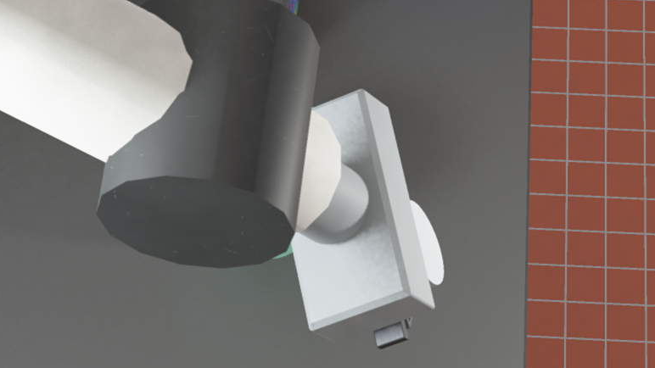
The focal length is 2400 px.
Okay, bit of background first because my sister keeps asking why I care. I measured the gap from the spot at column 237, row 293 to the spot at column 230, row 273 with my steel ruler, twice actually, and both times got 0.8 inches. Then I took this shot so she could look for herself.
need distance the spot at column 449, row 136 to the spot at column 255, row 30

28.7 inches

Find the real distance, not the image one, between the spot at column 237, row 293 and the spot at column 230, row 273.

It's 0.8 inches, as stated.

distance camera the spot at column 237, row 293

81 inches.

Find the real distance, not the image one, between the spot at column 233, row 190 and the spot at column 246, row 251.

I get 3.1 inches.

